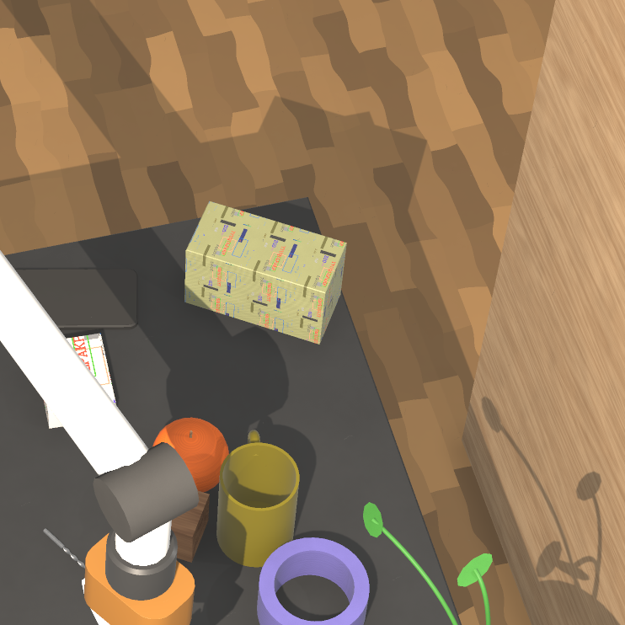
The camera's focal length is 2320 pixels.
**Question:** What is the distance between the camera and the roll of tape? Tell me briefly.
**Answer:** 2.24 m from the camera.

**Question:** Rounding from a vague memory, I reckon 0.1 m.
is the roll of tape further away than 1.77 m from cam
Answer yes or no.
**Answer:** yes

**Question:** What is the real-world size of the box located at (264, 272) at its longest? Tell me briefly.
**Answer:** I'd say 0.17 m.

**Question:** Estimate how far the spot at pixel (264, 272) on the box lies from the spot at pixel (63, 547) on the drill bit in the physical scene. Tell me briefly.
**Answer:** Roughly 0.35 m in a straight line.

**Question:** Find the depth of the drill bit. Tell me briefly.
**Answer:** Roughly 2.27 m.

